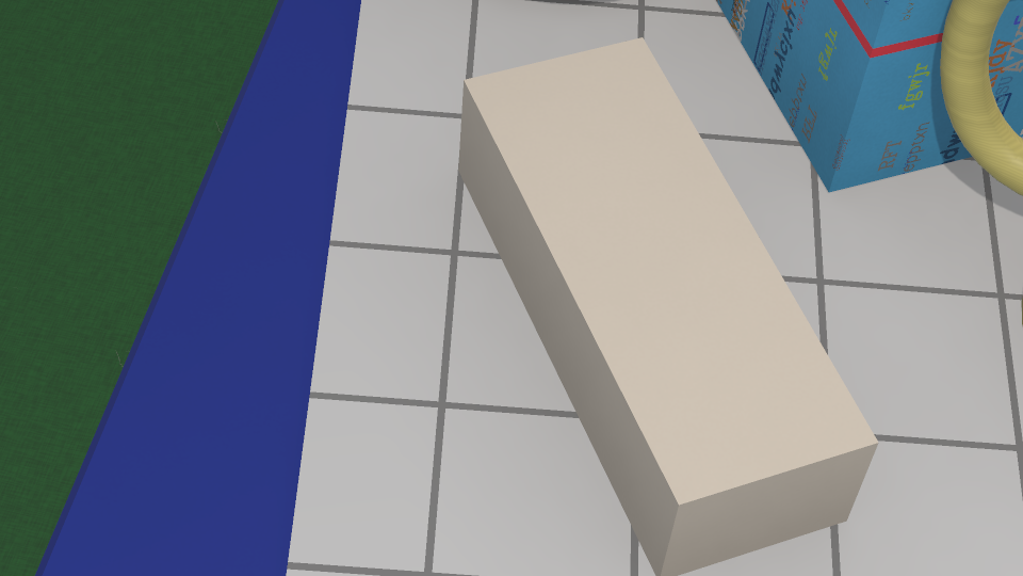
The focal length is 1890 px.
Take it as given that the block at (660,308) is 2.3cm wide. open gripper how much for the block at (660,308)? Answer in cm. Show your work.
Physical size = 2.3 cm, as given
Answer: 2.3 cm
